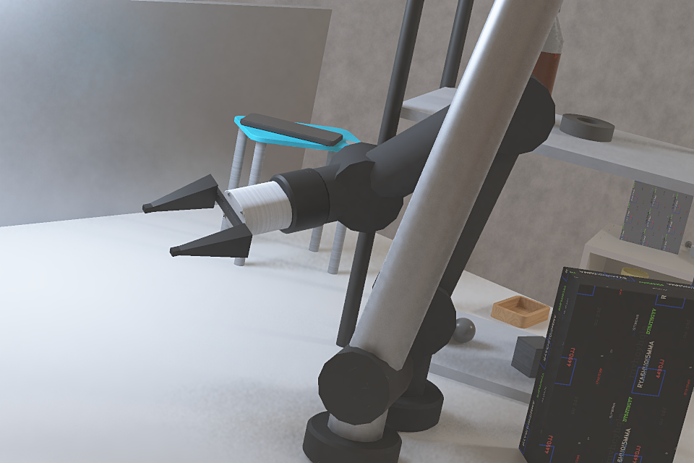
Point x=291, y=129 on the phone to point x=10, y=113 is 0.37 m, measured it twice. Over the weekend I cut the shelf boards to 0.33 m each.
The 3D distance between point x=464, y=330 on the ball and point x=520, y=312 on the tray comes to 0.24 m.
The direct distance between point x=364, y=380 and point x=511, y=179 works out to 2.91 m.
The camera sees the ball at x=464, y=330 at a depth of 1.81 m.
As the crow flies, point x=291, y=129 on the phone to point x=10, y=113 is 0.37 m.
